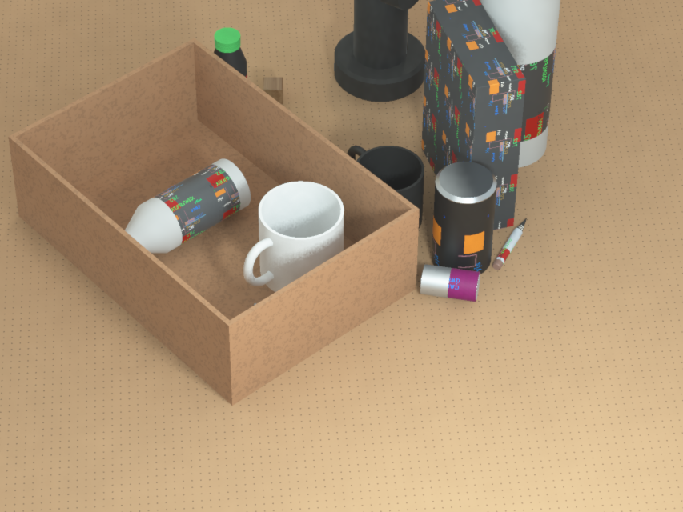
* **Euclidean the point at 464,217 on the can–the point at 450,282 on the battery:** 8 centimeters
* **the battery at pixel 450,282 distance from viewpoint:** 239 centimeters
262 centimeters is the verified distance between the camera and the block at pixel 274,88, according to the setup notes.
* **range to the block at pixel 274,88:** 262 centimeters
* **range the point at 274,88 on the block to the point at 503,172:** 34 centimeters
